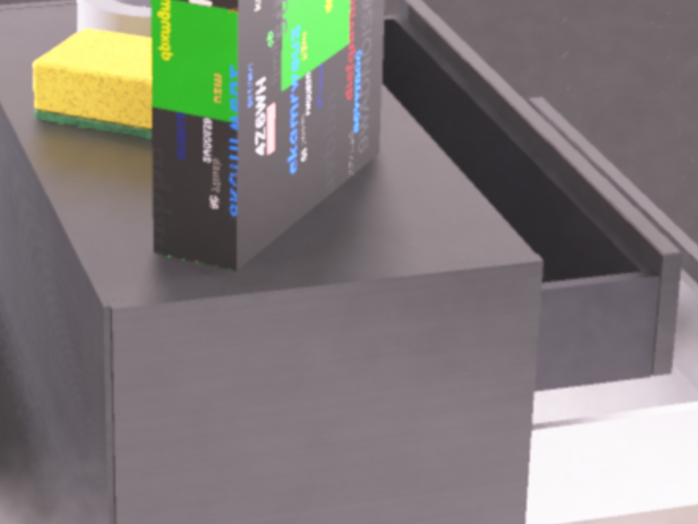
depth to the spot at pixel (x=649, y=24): 4.9 m.
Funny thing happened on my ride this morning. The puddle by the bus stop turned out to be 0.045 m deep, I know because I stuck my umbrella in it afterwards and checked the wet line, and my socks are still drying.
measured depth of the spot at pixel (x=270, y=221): 1.4 m.
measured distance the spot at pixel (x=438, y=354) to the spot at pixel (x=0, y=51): 0.4 m.
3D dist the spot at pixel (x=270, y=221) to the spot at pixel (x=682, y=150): 3 m.
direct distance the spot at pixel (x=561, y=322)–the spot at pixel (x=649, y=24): 3.5 m.
